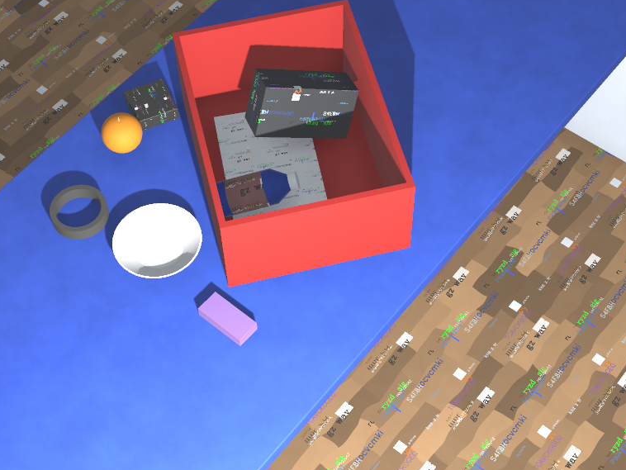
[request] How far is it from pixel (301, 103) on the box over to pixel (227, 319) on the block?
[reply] 1.2 feet
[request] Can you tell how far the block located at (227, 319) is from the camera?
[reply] 6.2 feet
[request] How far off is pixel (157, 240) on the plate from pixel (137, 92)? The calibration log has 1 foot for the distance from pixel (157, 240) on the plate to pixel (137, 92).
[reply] 1 foot
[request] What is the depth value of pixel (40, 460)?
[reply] 6 feet
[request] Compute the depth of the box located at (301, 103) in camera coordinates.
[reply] 6.7 feet
